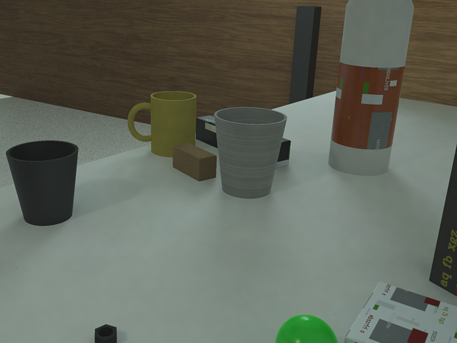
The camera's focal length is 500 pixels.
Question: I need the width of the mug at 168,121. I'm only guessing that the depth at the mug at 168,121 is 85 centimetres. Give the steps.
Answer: Depth ≈ 77.9 cm
Edges: (128, 124), (195, 124)
Span in pixels = 195 − 128 = 67 px
Physical span = depth × span in pixels / focal length = 77.9 × 67 / 500 = 10.4 cm
